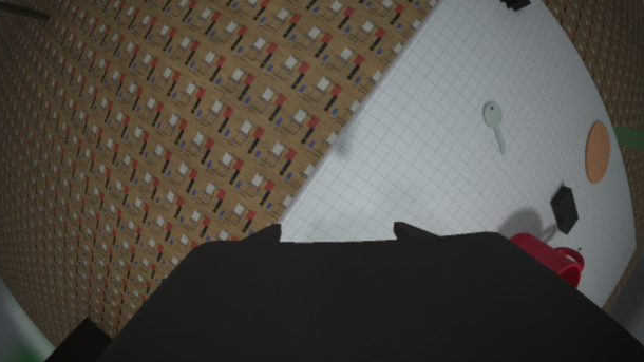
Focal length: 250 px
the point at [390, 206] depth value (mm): 204
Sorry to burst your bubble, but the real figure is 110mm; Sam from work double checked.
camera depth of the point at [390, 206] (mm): 110
